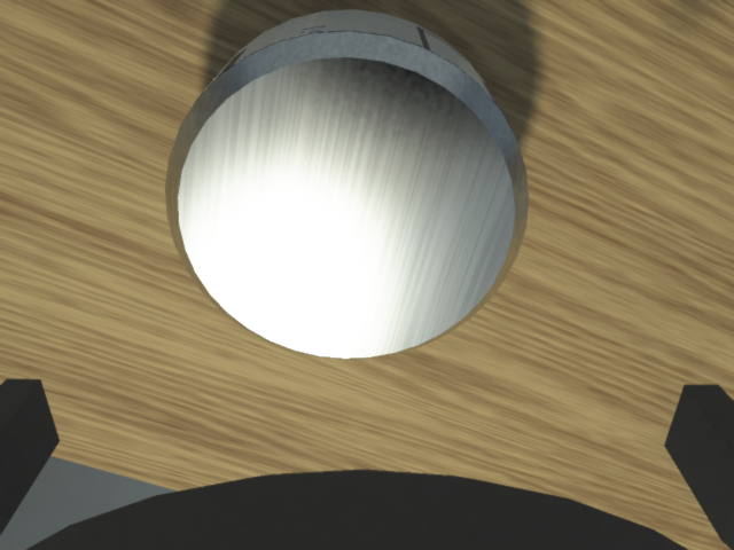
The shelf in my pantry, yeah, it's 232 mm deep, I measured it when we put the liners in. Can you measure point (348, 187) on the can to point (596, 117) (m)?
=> 0.074 m
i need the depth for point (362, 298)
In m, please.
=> 0.149 m
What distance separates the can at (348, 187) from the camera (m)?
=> 0.133 m
